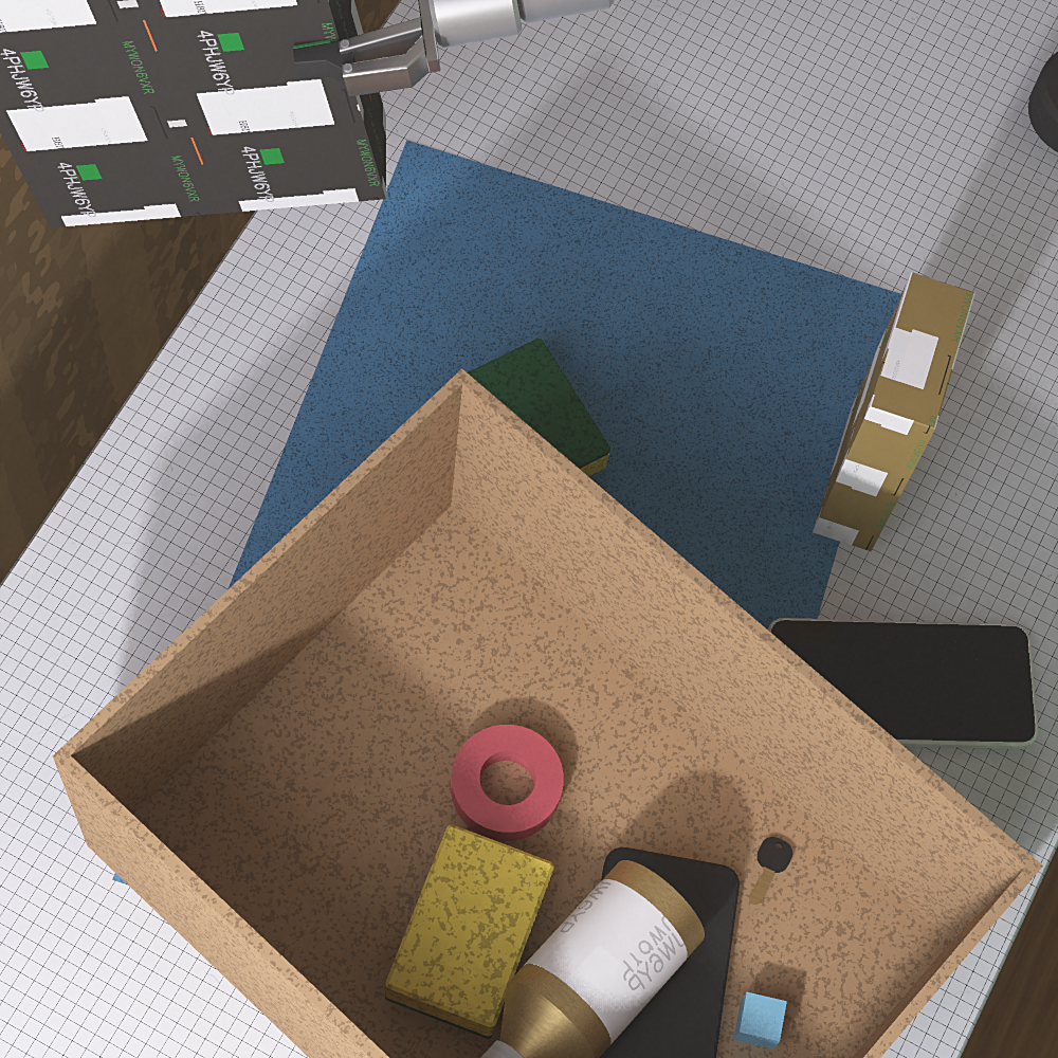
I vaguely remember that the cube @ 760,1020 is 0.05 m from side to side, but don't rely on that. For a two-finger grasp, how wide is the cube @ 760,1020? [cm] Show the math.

Depth: about 132.1 cm
Opposite edges: (738, 1015), (781, 1025)
Apparent size = sqrt((781 - 738)^2 + (1025 - 1015)^2) = 44 px
Focal length: about 2410 px
True size = depth * apparent size / focal length = 132.1 * 44 / 2410 = 2.4 cm
